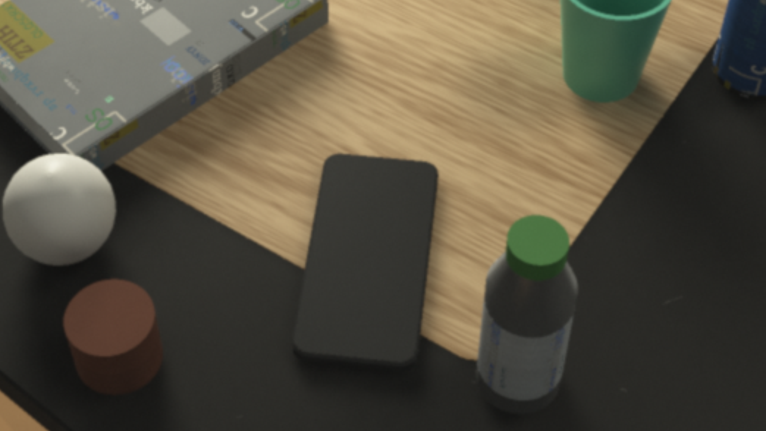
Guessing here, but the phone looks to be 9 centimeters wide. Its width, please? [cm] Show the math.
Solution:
Distance from the camera ≈ 83.7 cm
Opposite edges: (307, 254), (427, 268)
Size in the image = √((427 − 307)² + (268 − 254)²) = 121 px
Focal length ≈ 1440 px
True size = distance from the camera × size in the image ÷ focal length = 83.7 × 121 ÷ 1440 = 7.0 cm
